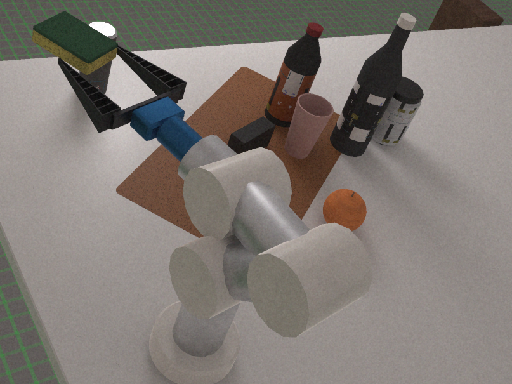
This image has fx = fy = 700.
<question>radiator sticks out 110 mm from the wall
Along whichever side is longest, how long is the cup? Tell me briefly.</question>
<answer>124 mm or so.</answer>
